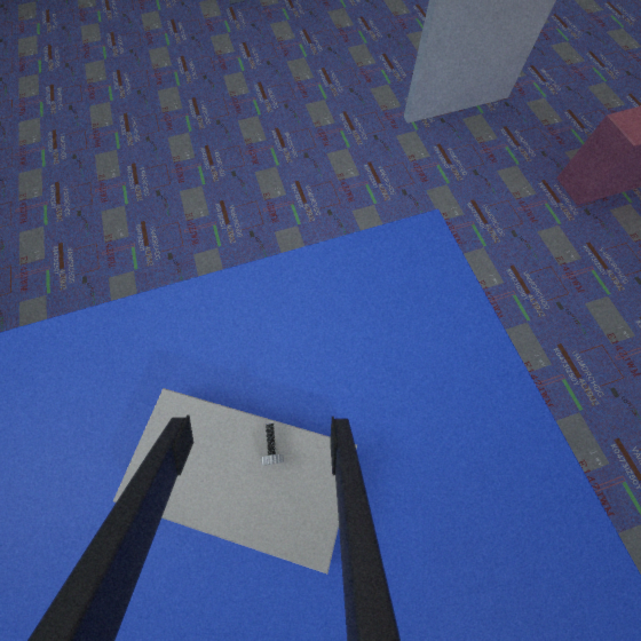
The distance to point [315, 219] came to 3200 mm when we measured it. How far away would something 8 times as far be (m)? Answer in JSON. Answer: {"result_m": 25.6}
